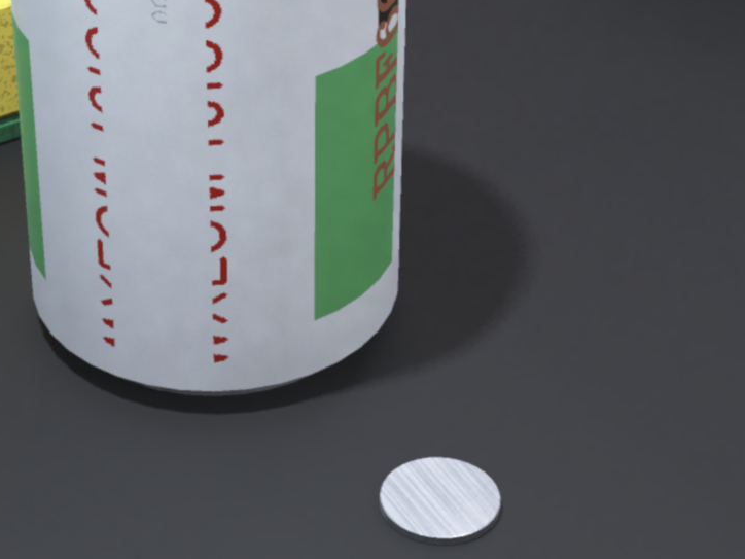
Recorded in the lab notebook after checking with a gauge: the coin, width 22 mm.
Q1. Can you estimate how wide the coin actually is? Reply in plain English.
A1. Based on your figure, 22 mm.

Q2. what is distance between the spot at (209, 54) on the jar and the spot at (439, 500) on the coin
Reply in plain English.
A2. Straight line: 94 mm.

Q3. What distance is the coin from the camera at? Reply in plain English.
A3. 432 mm from the camera.

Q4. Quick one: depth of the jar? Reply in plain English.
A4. 413 mm.

